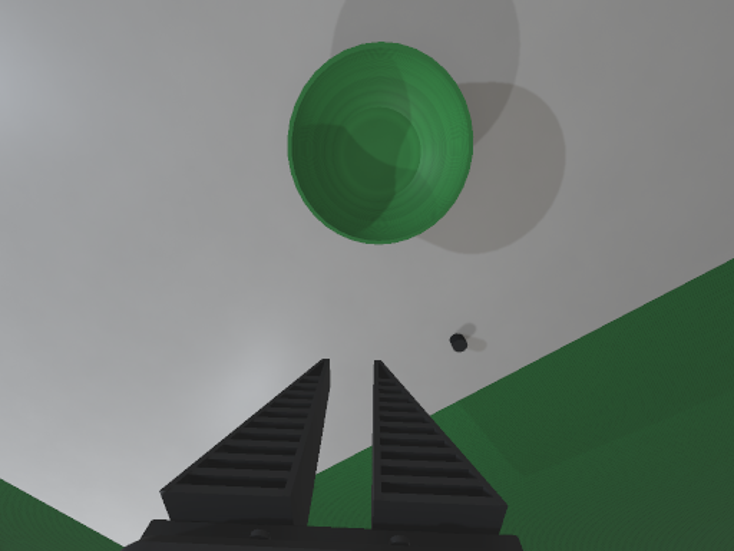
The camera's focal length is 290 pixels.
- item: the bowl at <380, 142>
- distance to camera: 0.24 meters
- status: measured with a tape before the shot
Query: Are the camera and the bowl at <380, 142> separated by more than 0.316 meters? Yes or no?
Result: No
